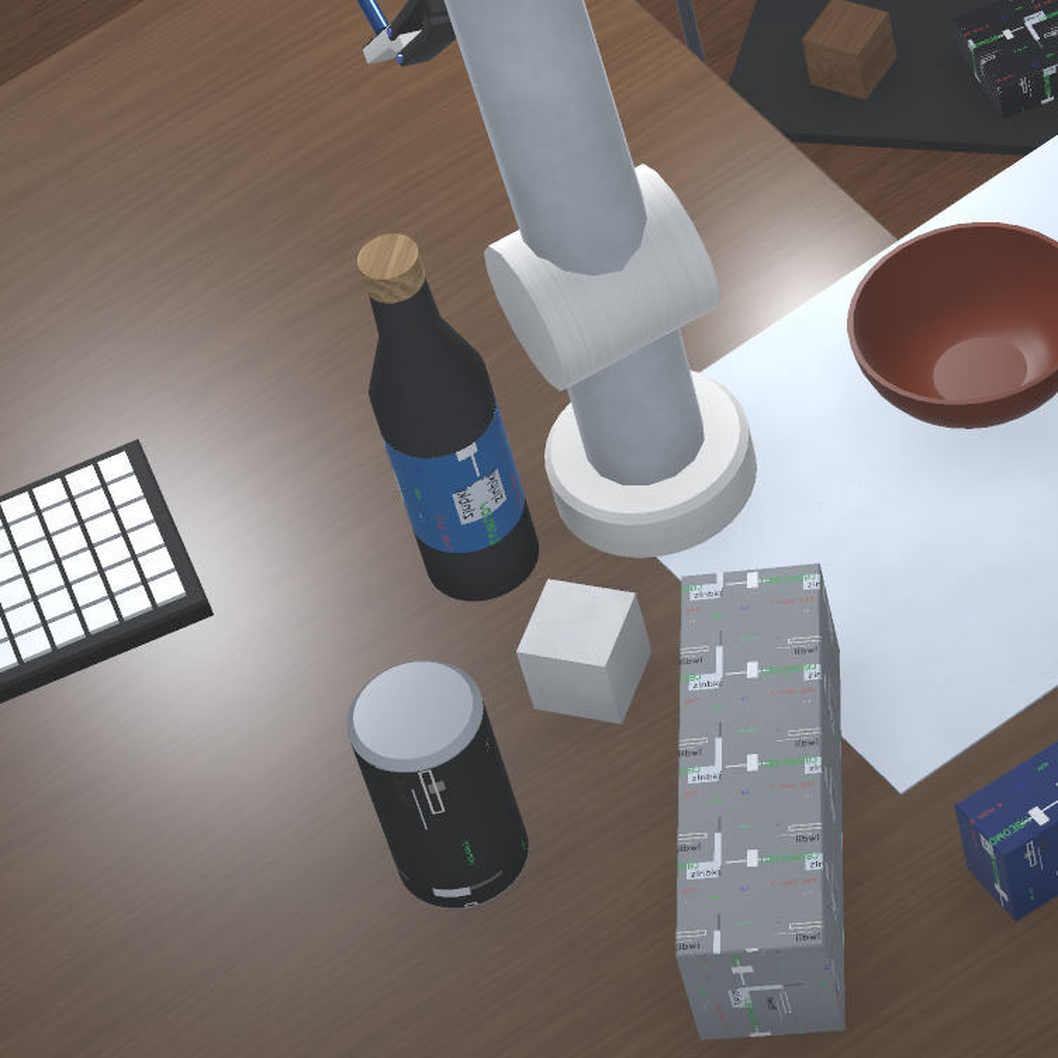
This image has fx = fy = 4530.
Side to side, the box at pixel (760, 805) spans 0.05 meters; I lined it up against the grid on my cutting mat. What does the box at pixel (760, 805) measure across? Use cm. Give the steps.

True size = 5.0 cm (given)
Answer: 5.0 cm
